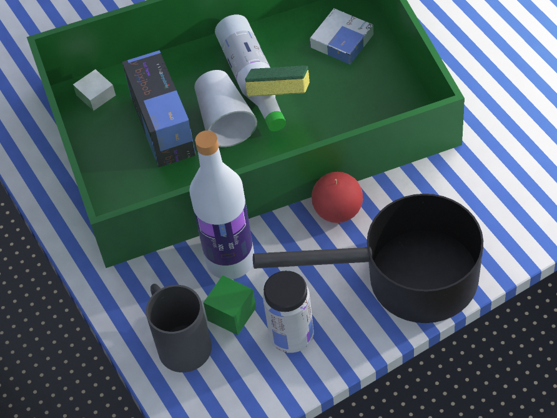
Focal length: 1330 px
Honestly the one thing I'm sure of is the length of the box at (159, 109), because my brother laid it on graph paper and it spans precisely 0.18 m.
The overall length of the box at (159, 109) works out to 0.18 m.
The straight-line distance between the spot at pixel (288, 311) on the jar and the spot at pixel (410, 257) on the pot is 0.26 m.
